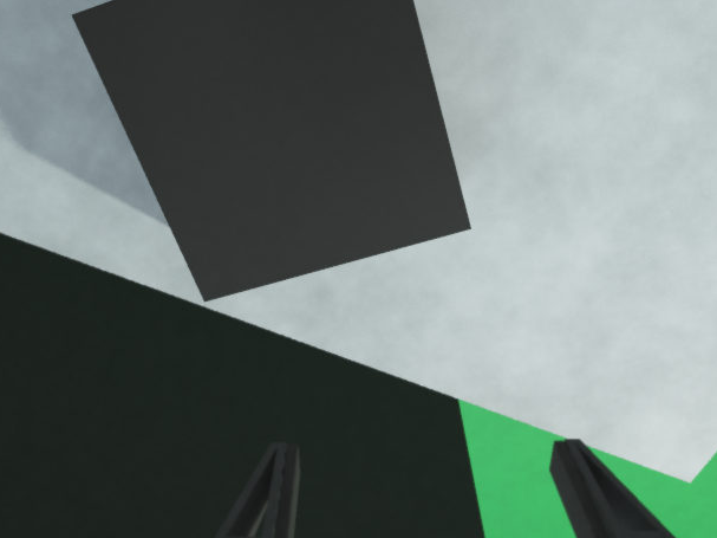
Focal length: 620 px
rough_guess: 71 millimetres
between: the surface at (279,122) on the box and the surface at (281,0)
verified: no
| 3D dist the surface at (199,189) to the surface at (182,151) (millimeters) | 24 |
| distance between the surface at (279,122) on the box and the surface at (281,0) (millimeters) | 64 |
